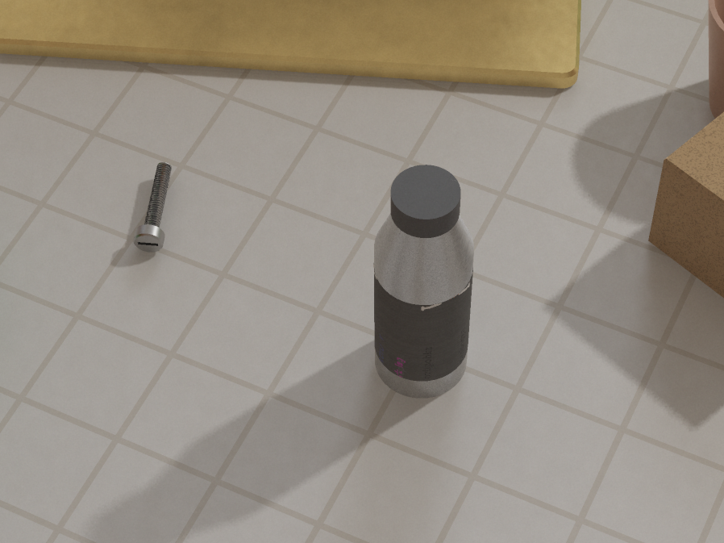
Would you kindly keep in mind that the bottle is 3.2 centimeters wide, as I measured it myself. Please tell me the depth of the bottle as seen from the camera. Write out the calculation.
Actual span ≈ 3.2 cm (from the question)
Opposite edges: (374, 281), (472, 281)
Span in pixels = 472 - 374 = 98 px
Focal length ≈ 1820 px
Depth = focal length · actual span / span in pixels = 1820 · 3.2 / 98 = 59.4 cm
